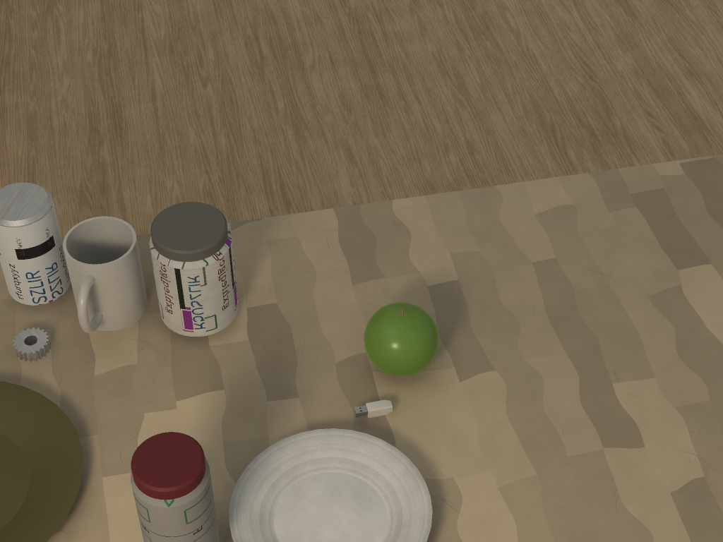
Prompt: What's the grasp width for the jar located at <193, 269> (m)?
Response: 0.079

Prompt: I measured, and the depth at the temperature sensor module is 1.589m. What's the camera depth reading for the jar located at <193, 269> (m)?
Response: 1.192

